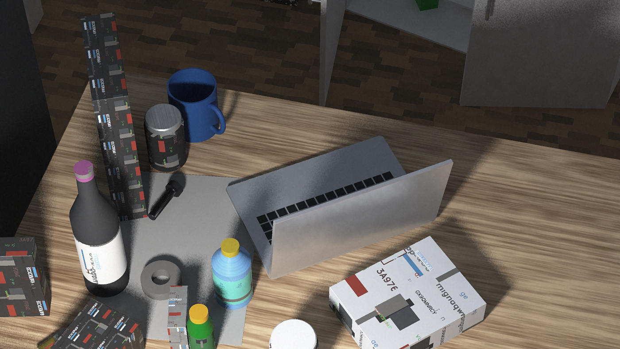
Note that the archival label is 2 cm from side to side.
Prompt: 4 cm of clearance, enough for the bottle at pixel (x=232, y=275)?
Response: No.

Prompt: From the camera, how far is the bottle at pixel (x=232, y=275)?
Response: The camera is 202 cm from the bottle at pixel (x=232, y=275).

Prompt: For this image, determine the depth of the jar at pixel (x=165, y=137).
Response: Maybe 220 cm.

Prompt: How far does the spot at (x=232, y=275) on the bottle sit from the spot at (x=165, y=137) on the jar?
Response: The distance is about 32 cm.

